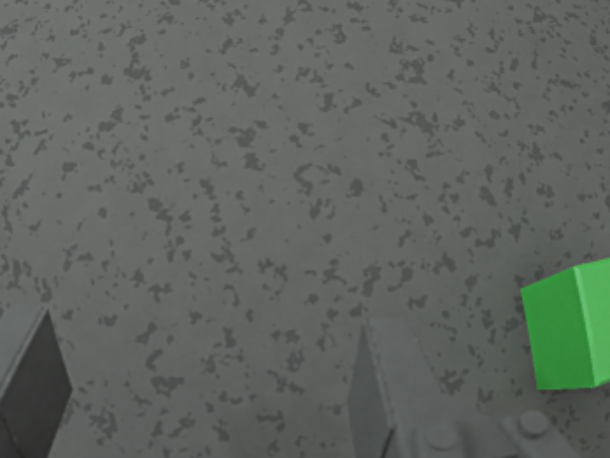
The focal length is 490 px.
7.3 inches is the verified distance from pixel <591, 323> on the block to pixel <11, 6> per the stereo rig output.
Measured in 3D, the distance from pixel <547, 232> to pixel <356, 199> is 2.2 inches.
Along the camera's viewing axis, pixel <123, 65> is 5 inches out.
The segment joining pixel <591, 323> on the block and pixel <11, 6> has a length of 7.3 inches.
